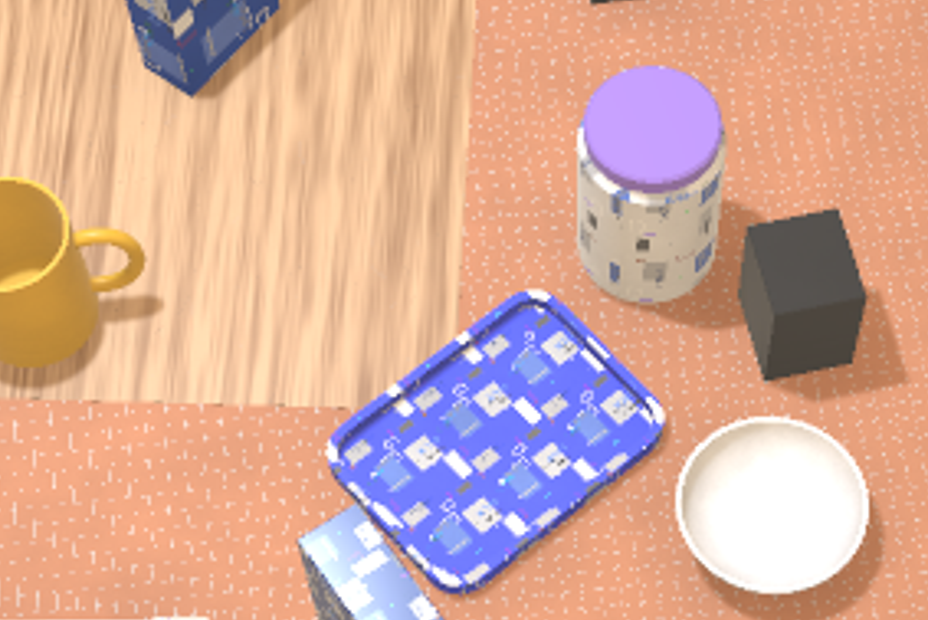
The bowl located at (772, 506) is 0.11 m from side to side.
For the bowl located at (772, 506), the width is 0.11 m.
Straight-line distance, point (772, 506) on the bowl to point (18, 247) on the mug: 0.48 m.
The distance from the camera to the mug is 1.41 m.
